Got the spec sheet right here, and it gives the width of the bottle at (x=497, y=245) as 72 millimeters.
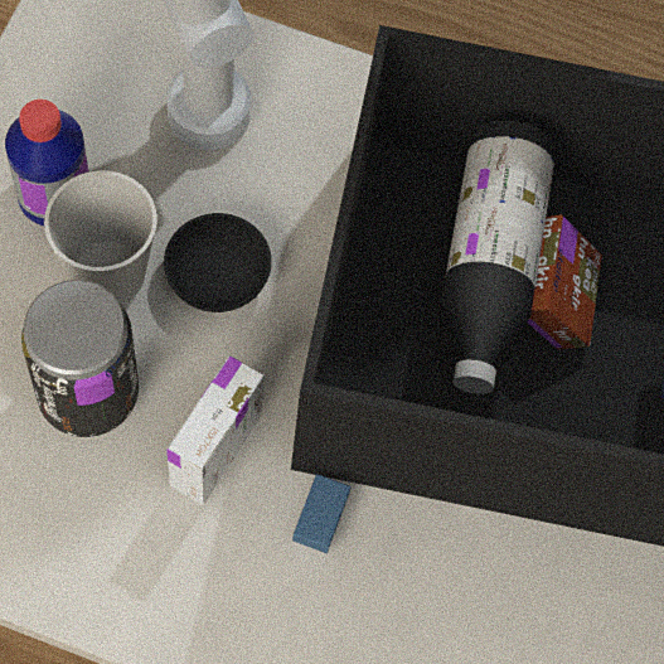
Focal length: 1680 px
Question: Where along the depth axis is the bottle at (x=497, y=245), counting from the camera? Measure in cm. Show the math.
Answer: True span ≈ 7.2 cm (your figure)
Edge pixels: (450, 250), (538, 263)
Span in the image = √((538 - 450)² + (263 - 250)²) = 89 px
Depth = focal length × true span / span in the image = 1680 × 7.2 / 89 = 135.9 cm
